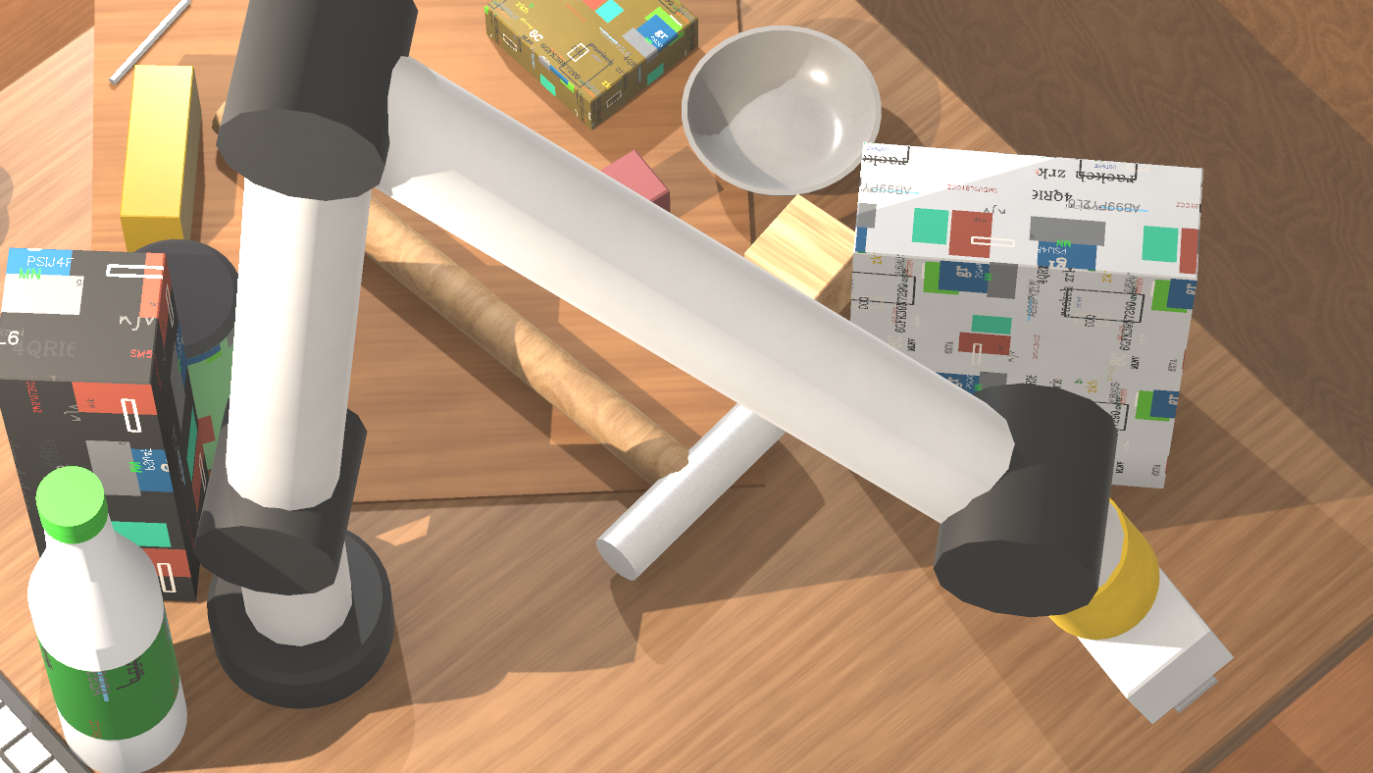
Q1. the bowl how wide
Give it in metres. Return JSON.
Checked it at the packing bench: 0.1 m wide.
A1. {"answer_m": 0.1}

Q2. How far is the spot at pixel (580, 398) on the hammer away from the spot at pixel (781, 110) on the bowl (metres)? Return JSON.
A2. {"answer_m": 0.2}

